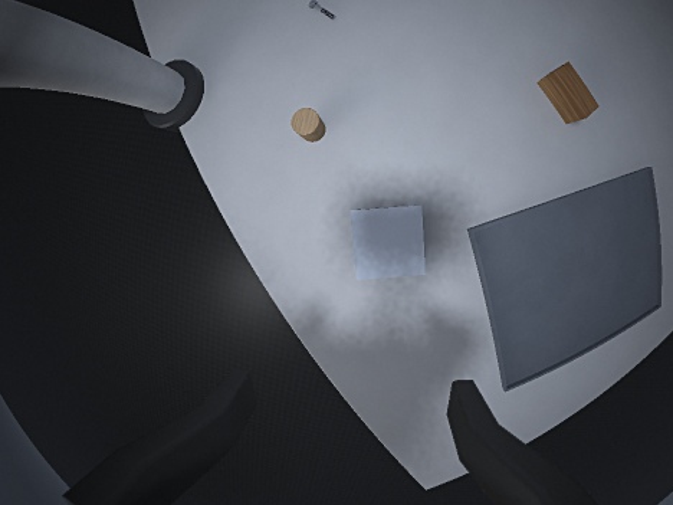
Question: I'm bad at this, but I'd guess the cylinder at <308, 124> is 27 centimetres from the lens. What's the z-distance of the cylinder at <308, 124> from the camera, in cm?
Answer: Approximately 27.6 centimetres

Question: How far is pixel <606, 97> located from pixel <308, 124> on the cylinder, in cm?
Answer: Approximately 39.4 centimetres

